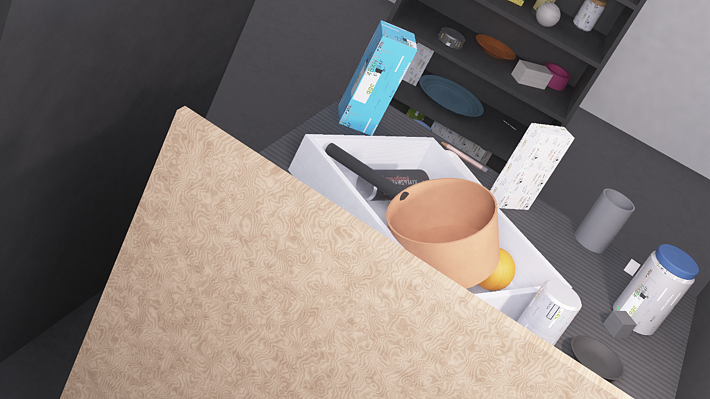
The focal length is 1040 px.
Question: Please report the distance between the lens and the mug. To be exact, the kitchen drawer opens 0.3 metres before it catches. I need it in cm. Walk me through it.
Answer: Physical size ≈ 12.6 cm
Opposite edges: (585, 247), (622, 194)
Apparent size = √((622 − 585)² + (247 − 194)²) = 65 px
Depth = focal length × physical size / apparent size = 1040 × 12.6 / 65 = 201.6 cm
